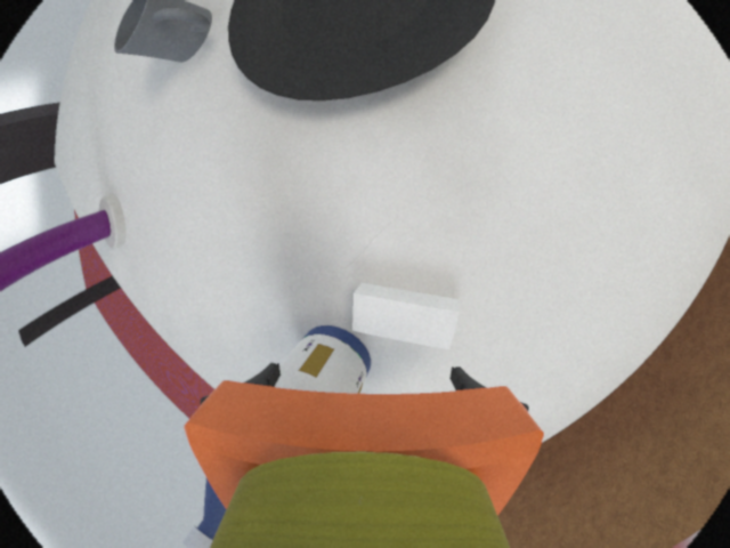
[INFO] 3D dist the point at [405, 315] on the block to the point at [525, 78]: 177 mm
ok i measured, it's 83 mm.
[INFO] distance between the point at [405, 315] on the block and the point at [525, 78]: 83 mm
